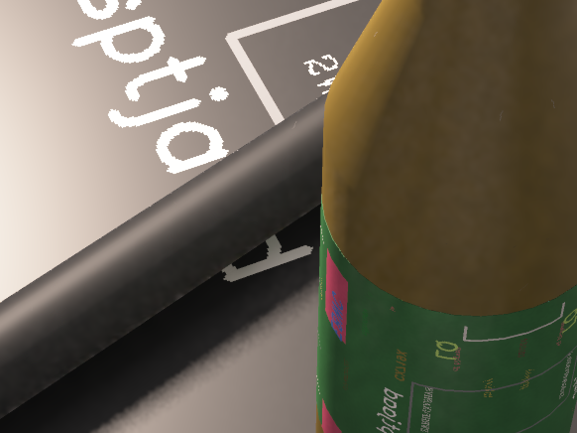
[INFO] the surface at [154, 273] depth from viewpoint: 499 millimetres
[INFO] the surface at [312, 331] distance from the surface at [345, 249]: 133 millimetres
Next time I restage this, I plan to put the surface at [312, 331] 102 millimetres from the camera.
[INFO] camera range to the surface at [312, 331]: 514 millimetres
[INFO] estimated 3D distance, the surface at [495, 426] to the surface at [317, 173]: 130 millimetres
